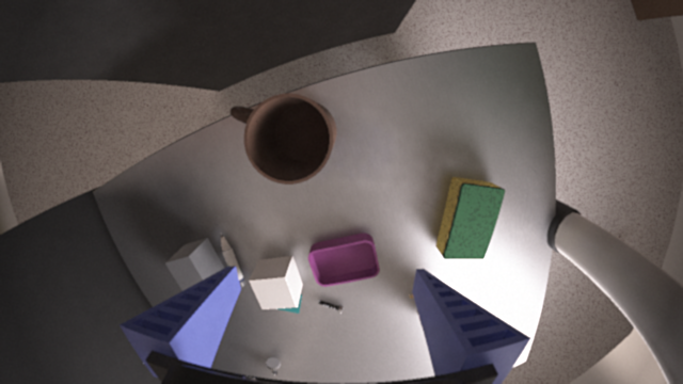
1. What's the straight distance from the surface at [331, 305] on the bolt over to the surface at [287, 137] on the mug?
27.1 centimeters
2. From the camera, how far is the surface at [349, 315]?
40.6 centimeters
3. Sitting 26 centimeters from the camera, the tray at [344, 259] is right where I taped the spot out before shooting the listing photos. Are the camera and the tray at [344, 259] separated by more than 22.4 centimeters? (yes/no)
yes
